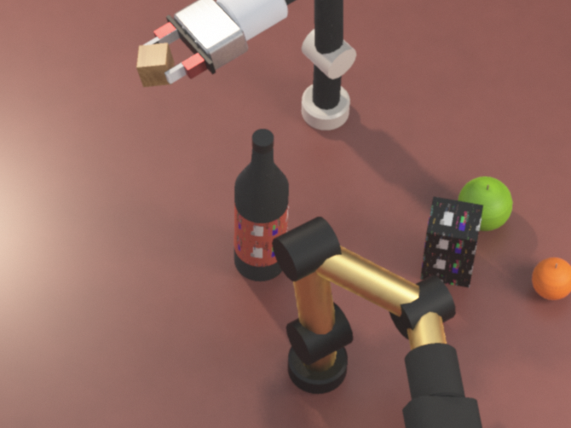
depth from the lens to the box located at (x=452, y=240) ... 3.1 meters.
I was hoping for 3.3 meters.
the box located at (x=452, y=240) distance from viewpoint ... 3.1 meters.
